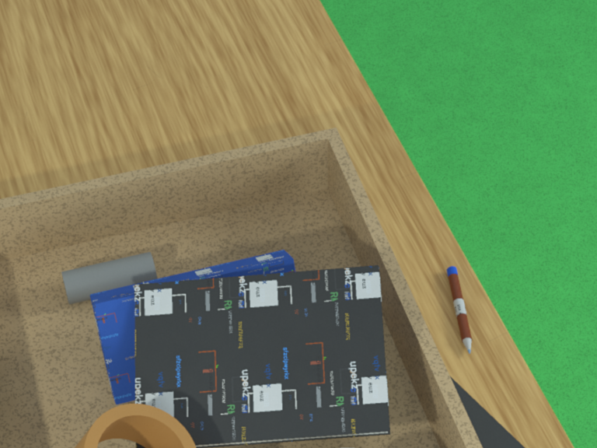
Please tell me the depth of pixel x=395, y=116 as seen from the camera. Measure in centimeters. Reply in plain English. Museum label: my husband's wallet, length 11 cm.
The camera is separated from pixel x=395, y=116 by 284.8 cm.
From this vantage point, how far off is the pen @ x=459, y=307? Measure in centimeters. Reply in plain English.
The pen @ x=459, y=307 has a depth from the camera of 132.6 cm.
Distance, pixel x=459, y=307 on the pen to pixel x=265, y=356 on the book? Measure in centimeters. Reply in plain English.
A string stretched from pixel x=459, y=307 on the pen to pixel x=265, y=356 on the book would measure 23.4 cm.
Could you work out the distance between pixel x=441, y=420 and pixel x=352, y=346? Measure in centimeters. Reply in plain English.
The distance from pixel x=441, y=420 to pixel x=352, y=346 is 10.5 cm.
